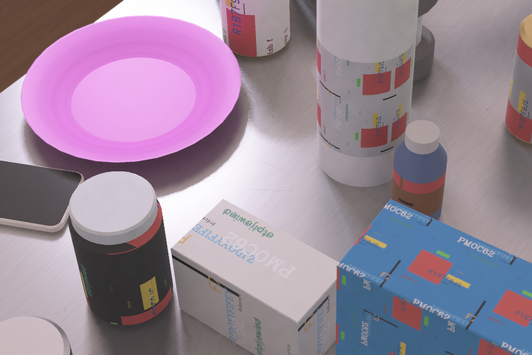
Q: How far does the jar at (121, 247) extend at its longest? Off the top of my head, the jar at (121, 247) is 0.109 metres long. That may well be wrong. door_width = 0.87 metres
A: 0.135 metres
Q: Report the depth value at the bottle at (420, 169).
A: 1.001 metres
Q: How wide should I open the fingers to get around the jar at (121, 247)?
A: 0.075 metres
